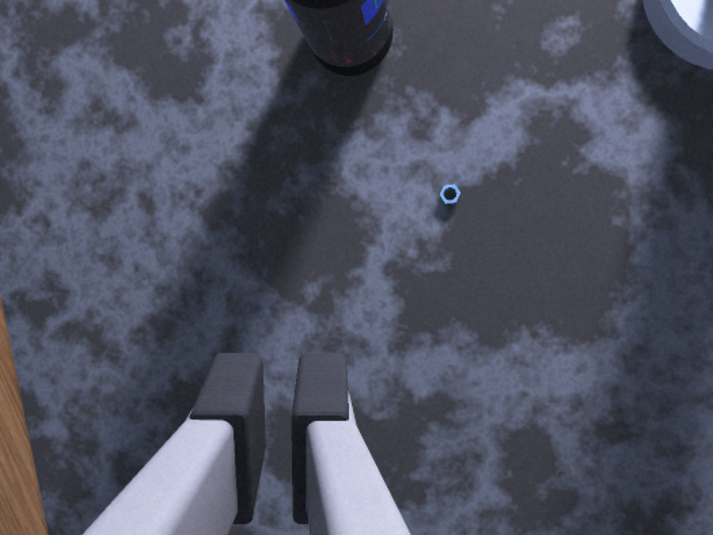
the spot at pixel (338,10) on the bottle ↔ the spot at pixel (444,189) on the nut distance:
109 mm
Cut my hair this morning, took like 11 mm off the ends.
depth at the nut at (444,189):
305 mm
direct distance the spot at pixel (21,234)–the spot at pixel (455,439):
281 mm
